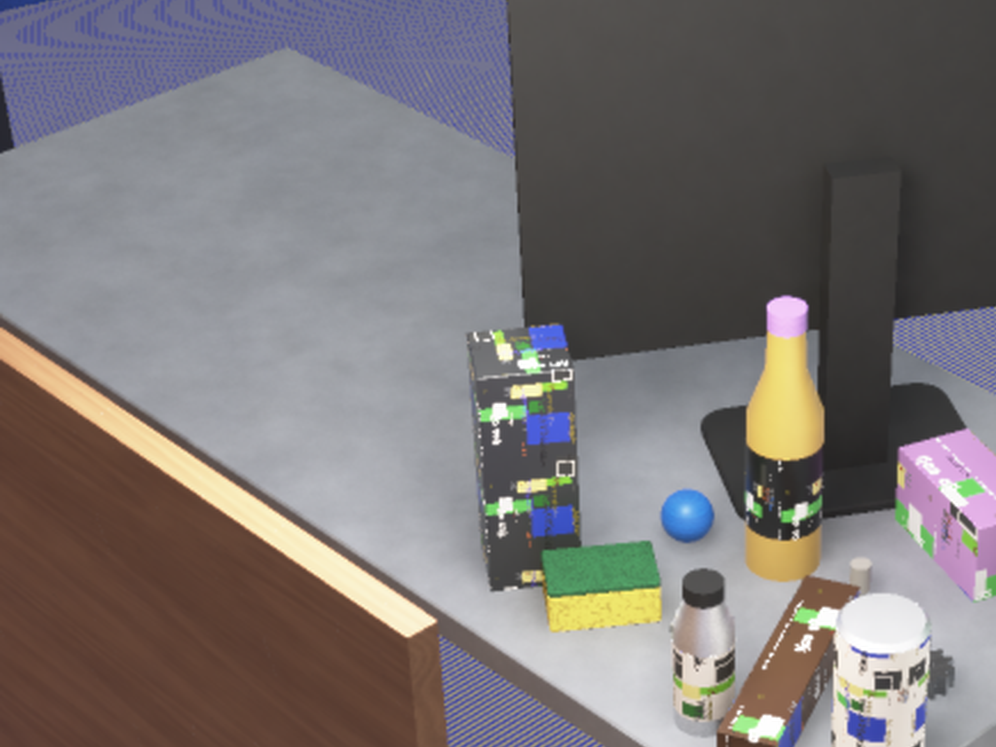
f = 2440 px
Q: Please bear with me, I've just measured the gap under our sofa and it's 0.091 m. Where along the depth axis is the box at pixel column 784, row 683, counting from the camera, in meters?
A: 1.76 m or so.
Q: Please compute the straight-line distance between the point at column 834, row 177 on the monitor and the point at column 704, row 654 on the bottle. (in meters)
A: Roughly 0.4 m.
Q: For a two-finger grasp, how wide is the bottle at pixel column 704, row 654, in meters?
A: Somewhere near 0.04 m.
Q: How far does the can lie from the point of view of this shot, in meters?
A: Close to 1.67 m.
